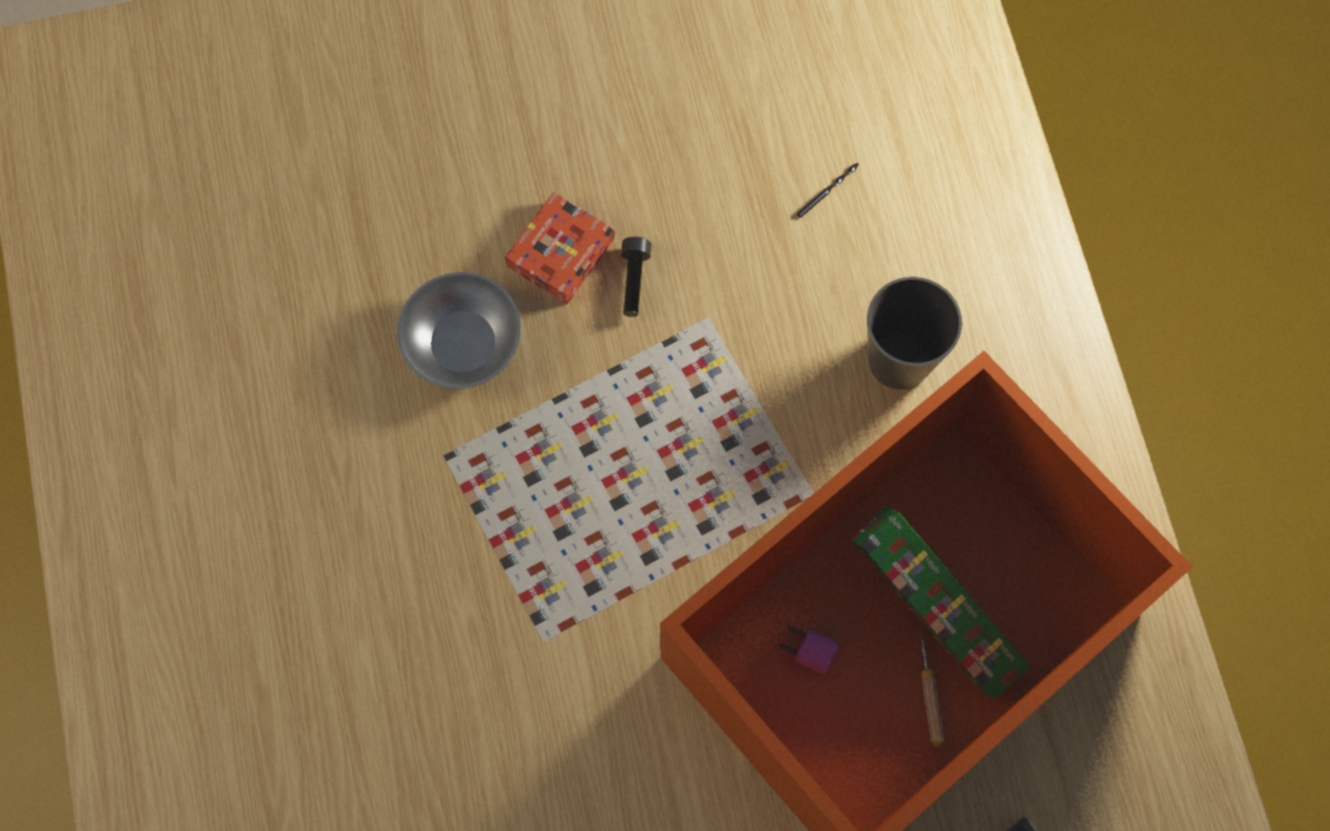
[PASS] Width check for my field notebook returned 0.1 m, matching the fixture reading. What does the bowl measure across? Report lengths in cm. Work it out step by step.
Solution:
Distance from the camera ≈ 173.4 cm
Edge pixels: (397, 330), (520, 330)
Size in pixels = 520 - 397 = 123 px
Focal length ≈ 1760 px
Real size = distance from the camera · size in pixels / focal length = 173.4 · 123 / 1760 = 12.1 cm
